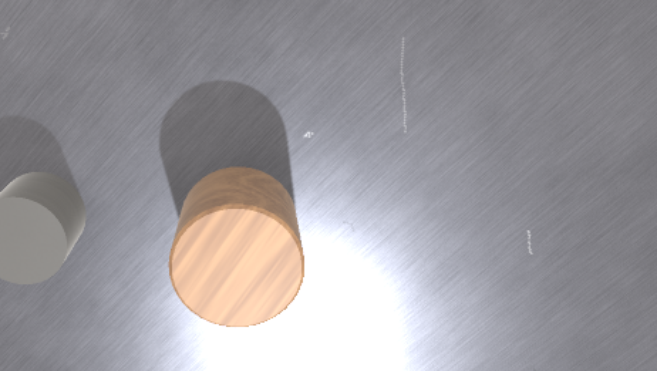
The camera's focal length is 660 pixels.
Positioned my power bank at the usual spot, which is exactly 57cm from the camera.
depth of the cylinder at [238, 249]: 19cm
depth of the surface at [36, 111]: 21cm
